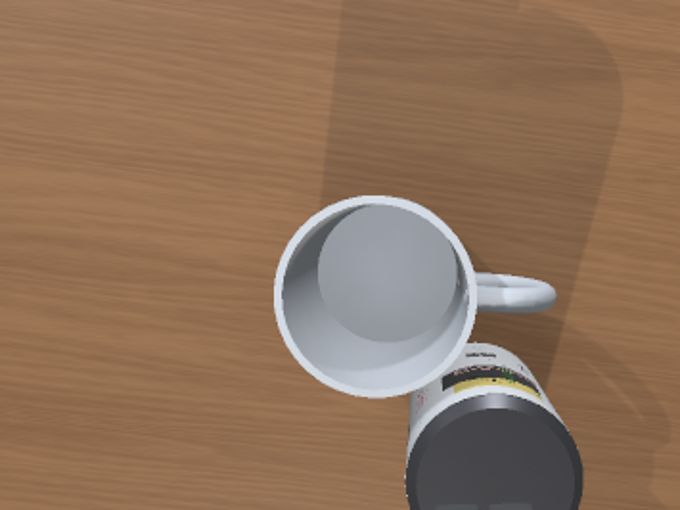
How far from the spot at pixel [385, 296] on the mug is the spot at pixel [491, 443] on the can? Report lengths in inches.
5.2

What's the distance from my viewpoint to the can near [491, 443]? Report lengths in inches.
11.5

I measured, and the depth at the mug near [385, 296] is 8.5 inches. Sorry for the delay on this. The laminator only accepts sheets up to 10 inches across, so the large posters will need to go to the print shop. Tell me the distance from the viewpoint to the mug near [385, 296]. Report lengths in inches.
8.5

